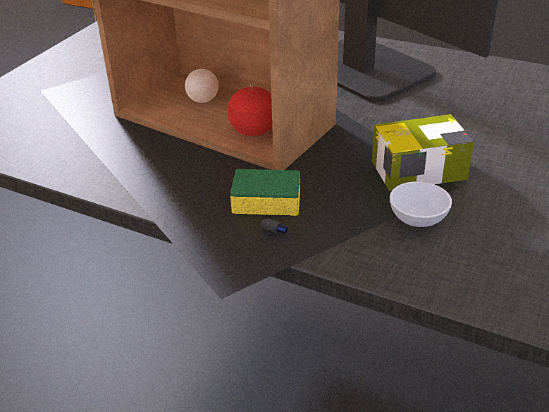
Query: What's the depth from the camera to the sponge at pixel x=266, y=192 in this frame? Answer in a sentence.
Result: The depth is 952 millimeters.
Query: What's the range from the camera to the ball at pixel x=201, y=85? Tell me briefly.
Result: 1168 millimeters, roughly.
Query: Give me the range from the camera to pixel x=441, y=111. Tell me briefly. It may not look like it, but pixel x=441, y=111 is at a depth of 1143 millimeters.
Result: 1143 millimeters from the camera.
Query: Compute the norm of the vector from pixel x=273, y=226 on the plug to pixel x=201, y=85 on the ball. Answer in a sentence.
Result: I get 335 millimeters.
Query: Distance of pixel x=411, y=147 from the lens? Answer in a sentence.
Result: That's 943 millimeters.
